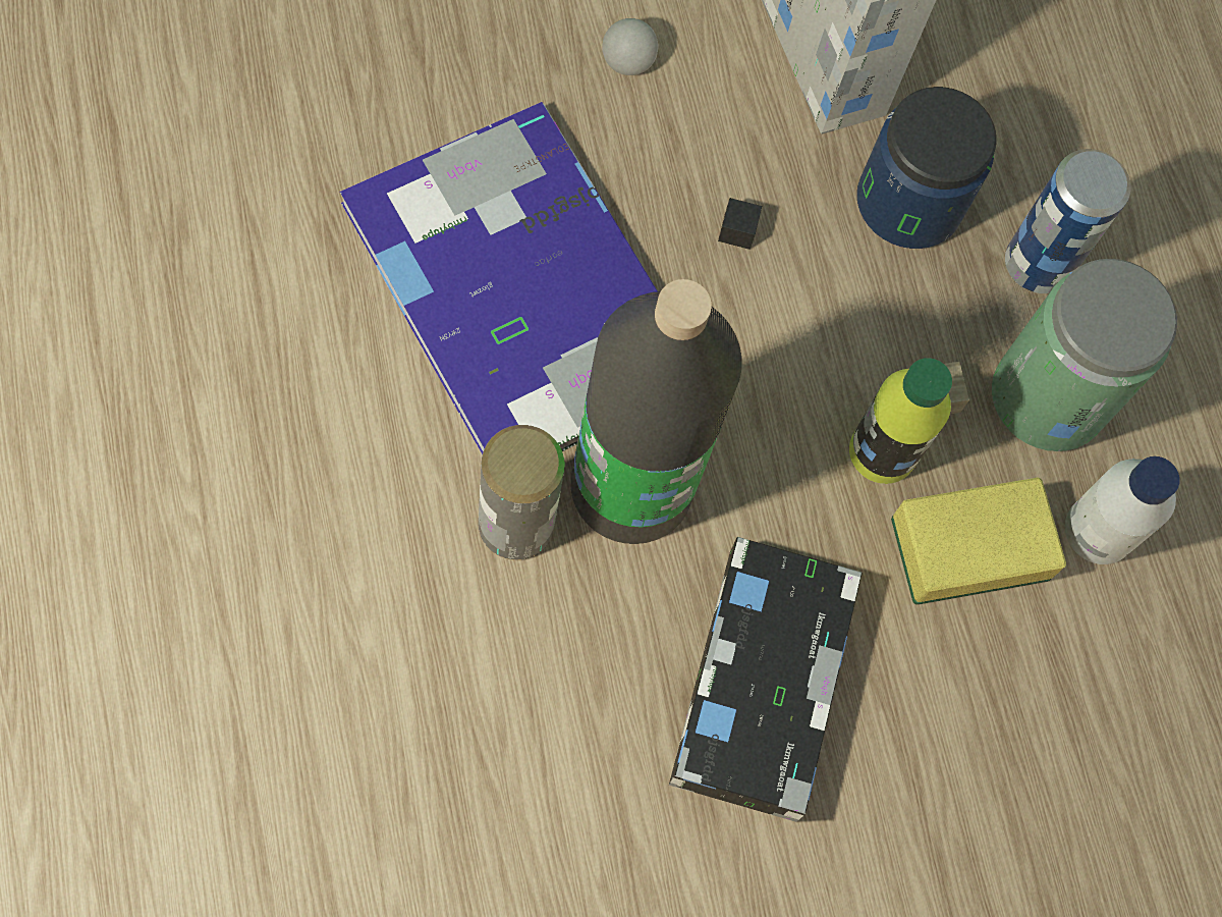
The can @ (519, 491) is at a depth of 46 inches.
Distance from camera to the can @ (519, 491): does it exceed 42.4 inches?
yes
